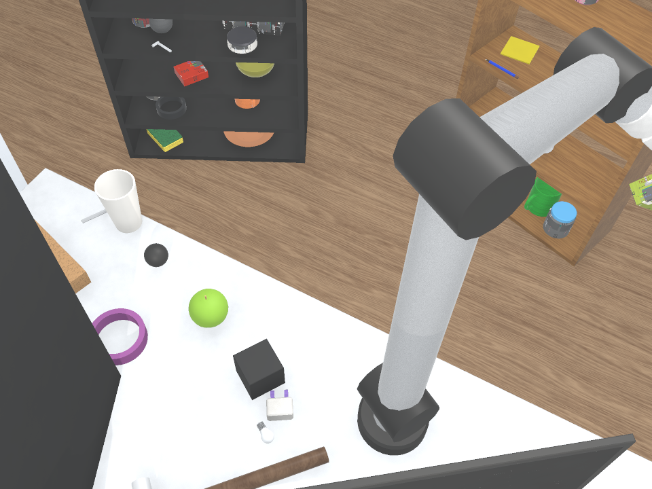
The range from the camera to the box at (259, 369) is 108 cm.
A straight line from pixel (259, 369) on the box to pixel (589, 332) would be 123 cm long.
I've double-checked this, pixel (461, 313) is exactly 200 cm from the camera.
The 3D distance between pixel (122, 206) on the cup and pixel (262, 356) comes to 38 cm.
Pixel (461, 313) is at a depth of 200 cm.
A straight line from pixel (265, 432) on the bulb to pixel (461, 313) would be 106 cm long.
